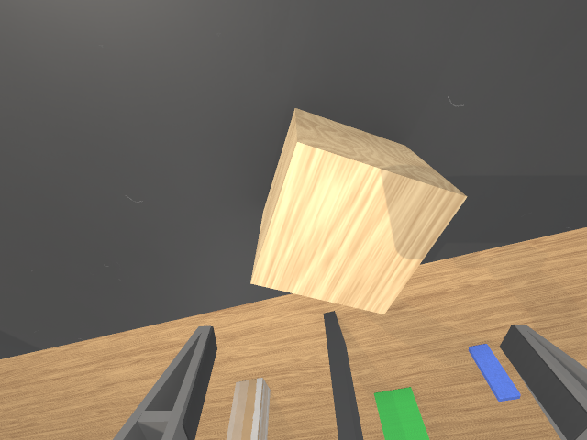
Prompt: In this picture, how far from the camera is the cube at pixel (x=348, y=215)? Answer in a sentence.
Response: The cube at pixel (x=348, y=215) sits about 84 mm away.

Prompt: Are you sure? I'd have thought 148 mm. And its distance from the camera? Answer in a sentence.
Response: The camera is 84 mm from the cube at pixel (x=348, y=215).

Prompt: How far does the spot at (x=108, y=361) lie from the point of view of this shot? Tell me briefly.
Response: Looks like 1496 mm.

